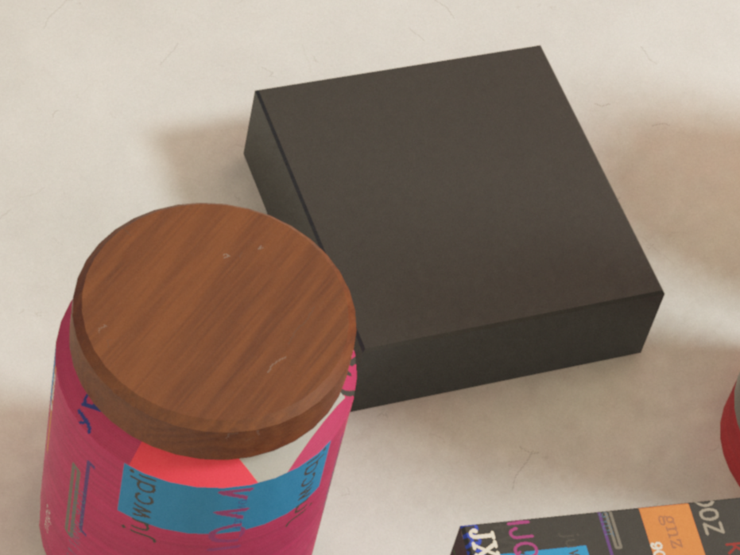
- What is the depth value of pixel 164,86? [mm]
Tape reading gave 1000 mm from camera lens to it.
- 1000 mm.
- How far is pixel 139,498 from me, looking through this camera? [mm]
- Around 779 mm.
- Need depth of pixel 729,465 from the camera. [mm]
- Around 929 mm.
